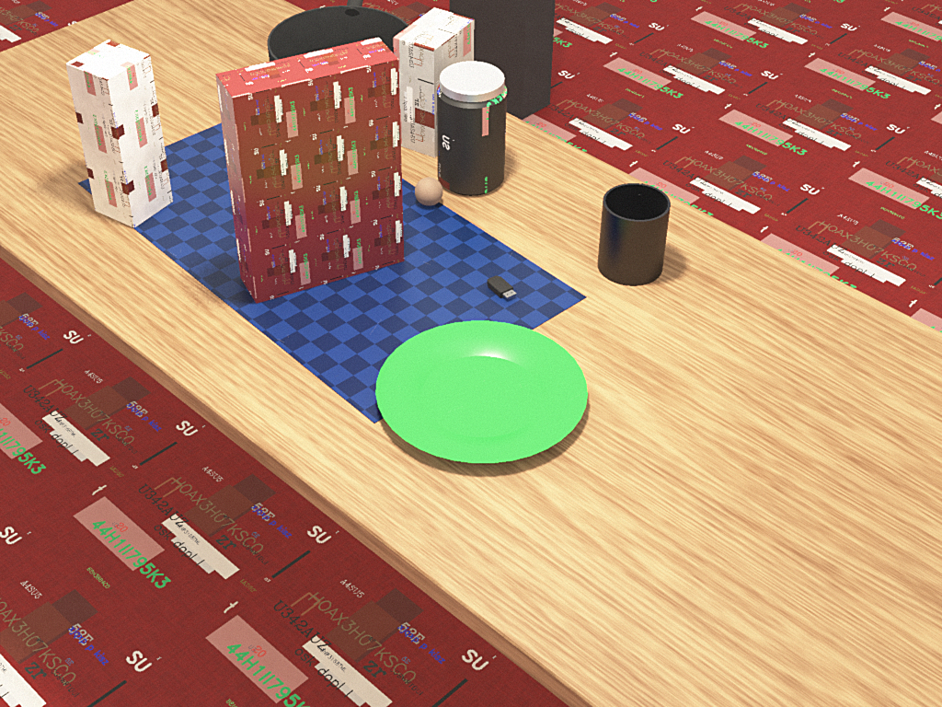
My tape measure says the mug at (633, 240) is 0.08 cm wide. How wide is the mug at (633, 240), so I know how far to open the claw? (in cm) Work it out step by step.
0.08 cm can't be right, so I'll go by the picture.
Depth ≈ 163.4 cm
Edge pixels: (600, 231), (666, 237)
Size in pixels = √((666 − 600)² + (237 − 231)²) = 66 px
Focal length ≈ 1390 px
Real size = depth × size in pixels ÷ focal length = 163.4 × 66 ÷ 1390 = 7.8 cm
